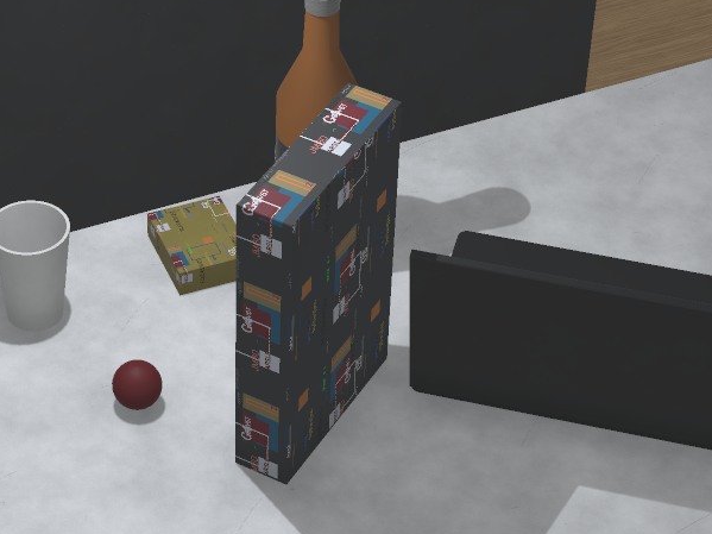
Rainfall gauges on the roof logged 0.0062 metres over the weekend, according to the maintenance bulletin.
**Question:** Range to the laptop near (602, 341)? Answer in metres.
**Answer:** 2.02 metres

